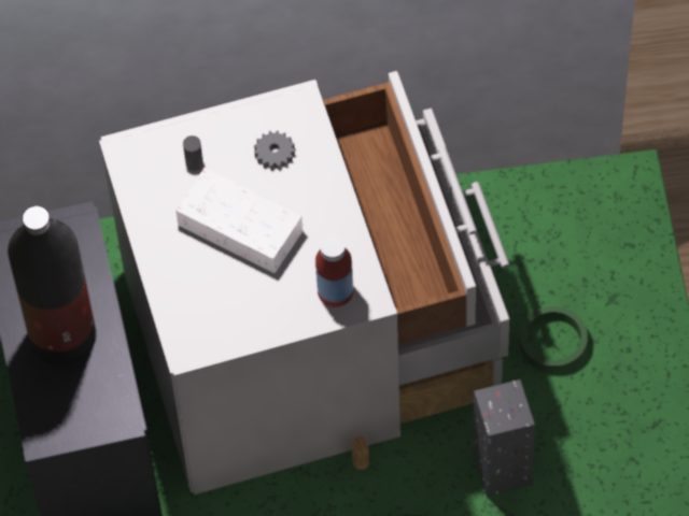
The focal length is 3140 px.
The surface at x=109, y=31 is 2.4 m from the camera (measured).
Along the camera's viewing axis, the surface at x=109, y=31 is 2.4 m out.
